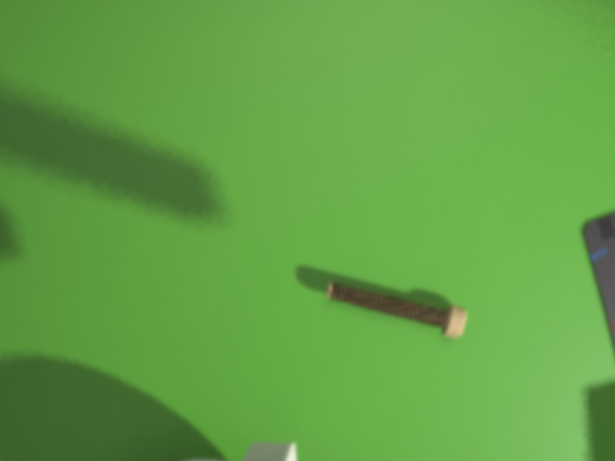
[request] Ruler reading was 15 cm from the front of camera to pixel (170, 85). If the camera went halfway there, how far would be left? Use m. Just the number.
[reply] 0.075
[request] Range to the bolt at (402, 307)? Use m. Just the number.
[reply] 0.143
